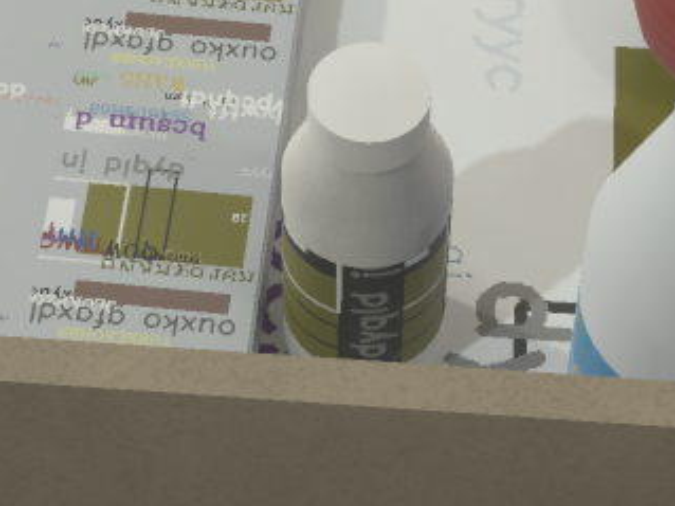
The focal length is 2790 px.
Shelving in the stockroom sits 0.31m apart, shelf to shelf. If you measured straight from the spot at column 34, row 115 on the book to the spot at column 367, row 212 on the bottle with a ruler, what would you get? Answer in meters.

0.13

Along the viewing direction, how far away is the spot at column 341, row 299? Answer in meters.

0.71

